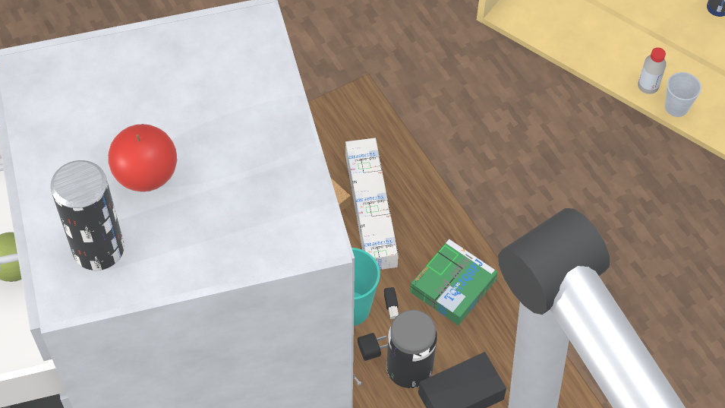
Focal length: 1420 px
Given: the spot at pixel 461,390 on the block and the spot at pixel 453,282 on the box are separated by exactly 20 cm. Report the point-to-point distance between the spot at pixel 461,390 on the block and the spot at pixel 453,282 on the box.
I get 20 cm.
